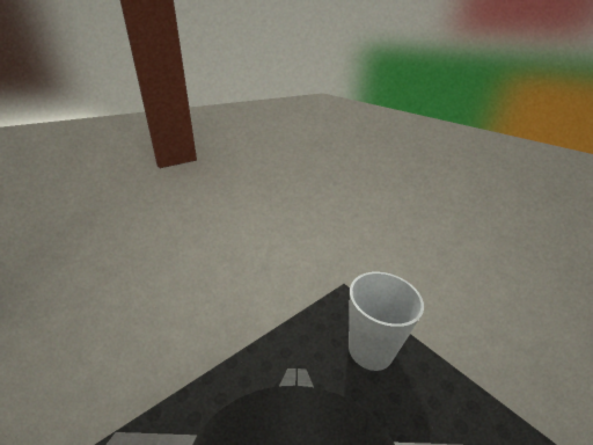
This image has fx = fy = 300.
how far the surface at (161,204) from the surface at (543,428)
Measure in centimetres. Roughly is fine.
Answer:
208 centimetres
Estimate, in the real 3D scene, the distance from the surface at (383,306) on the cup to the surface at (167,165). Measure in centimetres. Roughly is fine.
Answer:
247 centimetres
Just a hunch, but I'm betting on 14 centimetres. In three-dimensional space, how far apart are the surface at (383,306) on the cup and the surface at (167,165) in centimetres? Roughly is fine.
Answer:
247 centimetres
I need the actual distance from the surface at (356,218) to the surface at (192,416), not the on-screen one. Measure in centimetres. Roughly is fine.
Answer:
168 centimetres
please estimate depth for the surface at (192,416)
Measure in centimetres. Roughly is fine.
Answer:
31 centimetres
